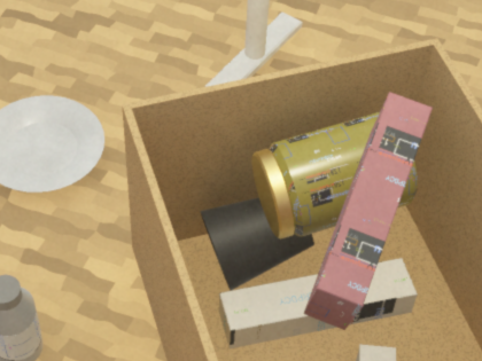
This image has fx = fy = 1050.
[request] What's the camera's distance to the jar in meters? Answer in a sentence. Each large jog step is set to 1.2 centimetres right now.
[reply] The depth of the jar is 0.908 m.
